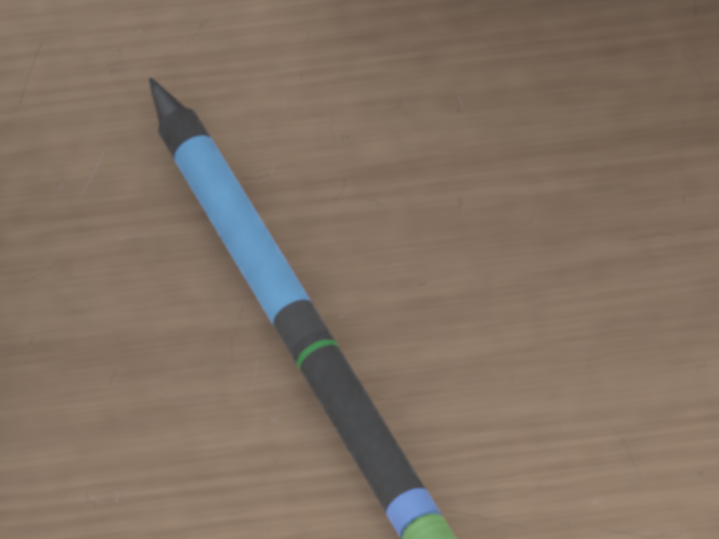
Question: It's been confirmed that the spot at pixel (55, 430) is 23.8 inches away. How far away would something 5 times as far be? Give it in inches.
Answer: 119

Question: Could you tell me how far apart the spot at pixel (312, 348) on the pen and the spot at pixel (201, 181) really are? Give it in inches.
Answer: 2

